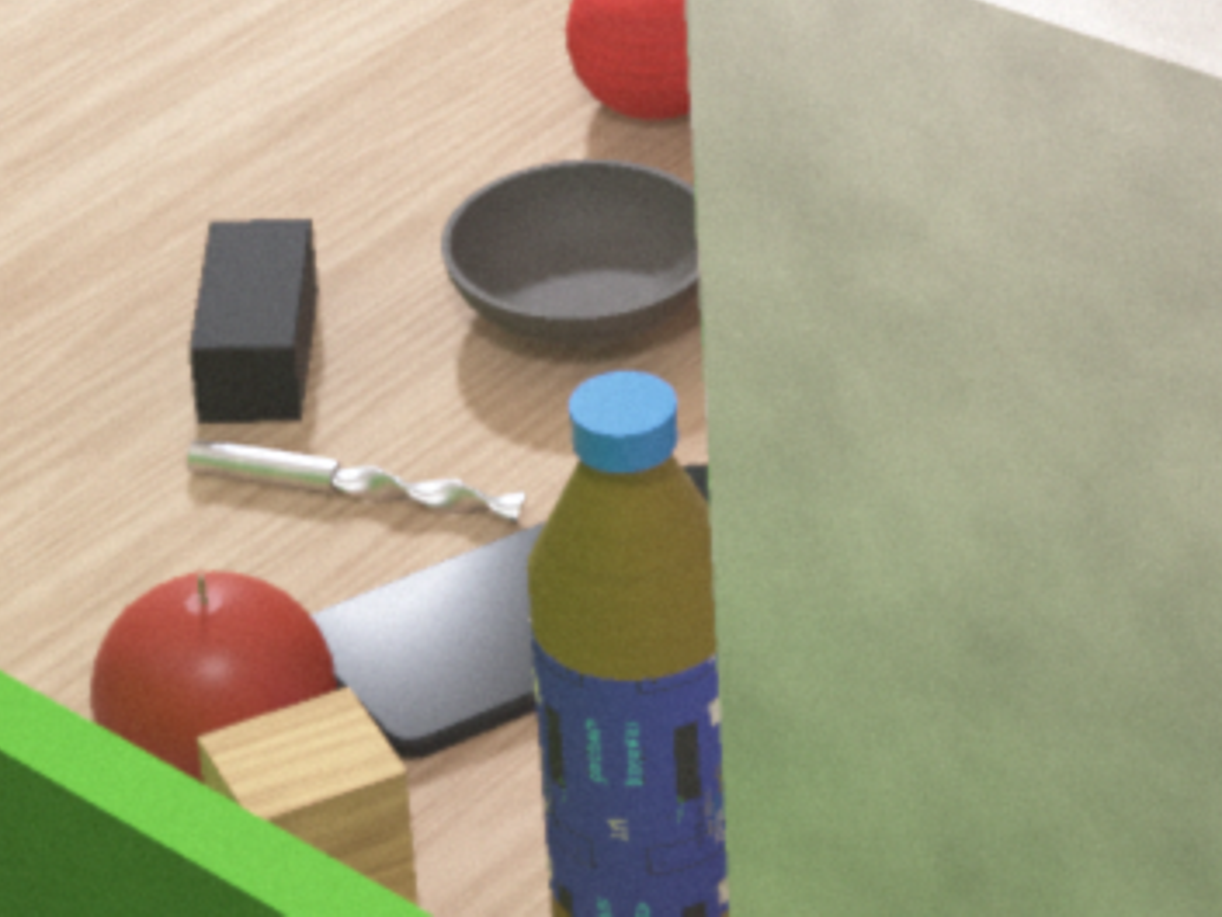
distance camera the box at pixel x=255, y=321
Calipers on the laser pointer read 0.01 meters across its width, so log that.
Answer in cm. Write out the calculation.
Physical span ≈ 3.9 cm
Edges: (196, 321), (314, 321)
Span in pixels = 314 - 196 = 118 px
Focal length ≈ 5580 px
Distance from the camera = focal length × physical span / span in pixels = 5580 × 3.9 / 118 = 184.4 cm
